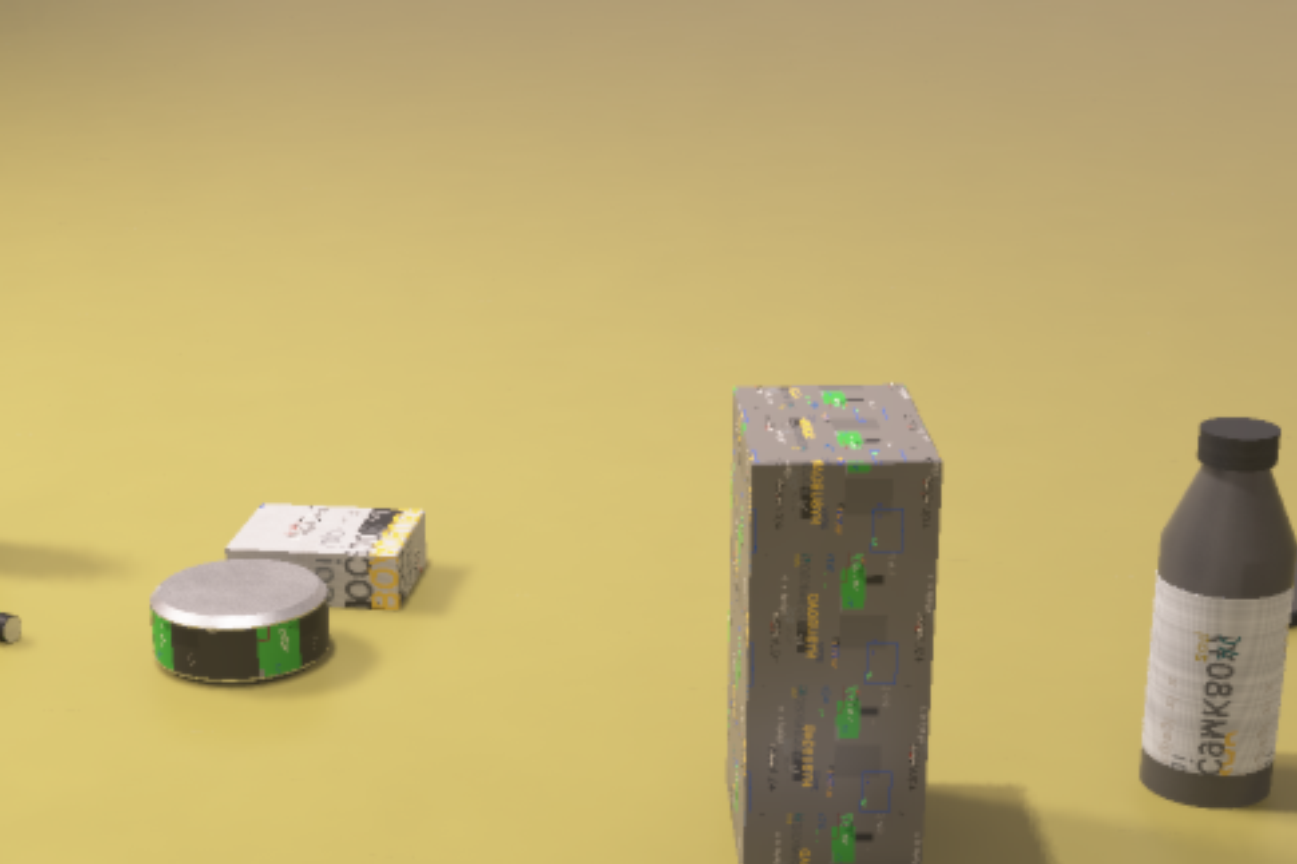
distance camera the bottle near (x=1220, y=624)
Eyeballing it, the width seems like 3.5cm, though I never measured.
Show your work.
True size ≈ 5.0 cm
Edges: (1153, 605), (1286, 618)
Apparent size = √((1286 - 1153)² + (618 - 605)²) = 134 px
Focal length ≈ 2290 px
Distance from the camera = focal length · true size / apparent size = 2290 · 5.0 / 134 = 85.4 cm
